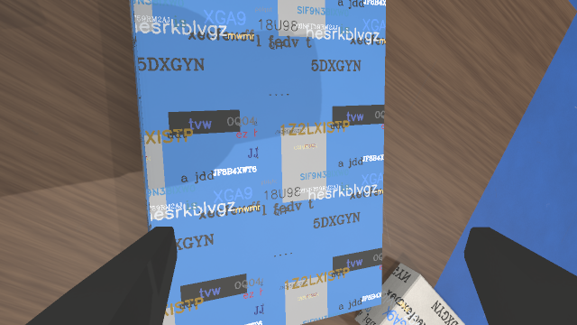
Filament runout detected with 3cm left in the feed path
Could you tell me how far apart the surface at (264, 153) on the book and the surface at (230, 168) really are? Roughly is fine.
From the surface at (264, 153) on the book to the surface at (230, 168) it is 2cm.
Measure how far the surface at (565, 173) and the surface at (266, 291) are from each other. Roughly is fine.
The surface at (565, 173) and the surface at (266, 291) are 26cm apart.
